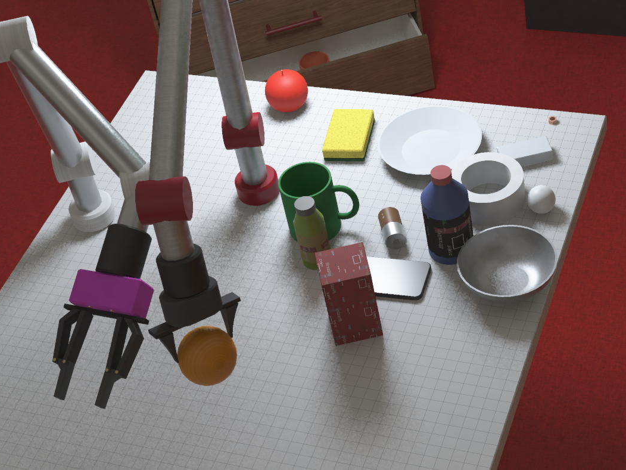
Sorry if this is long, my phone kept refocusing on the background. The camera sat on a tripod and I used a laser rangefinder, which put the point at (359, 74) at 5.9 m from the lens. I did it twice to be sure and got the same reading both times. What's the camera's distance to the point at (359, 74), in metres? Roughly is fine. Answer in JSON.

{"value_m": 5.9}

